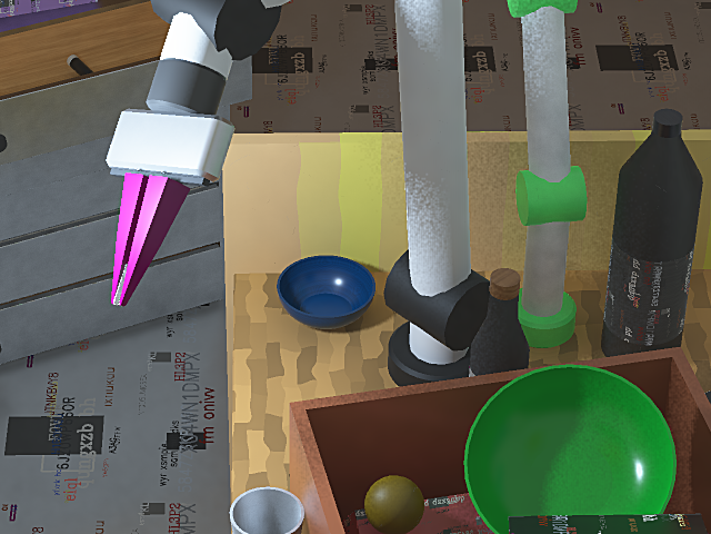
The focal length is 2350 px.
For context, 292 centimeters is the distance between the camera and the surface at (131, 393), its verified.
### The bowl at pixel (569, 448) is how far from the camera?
Around 177 centimeters.

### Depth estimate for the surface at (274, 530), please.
Around 181 centimeters.

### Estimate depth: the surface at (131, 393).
292 centimeters.

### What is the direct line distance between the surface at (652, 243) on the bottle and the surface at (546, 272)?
Around 11 centimeters.

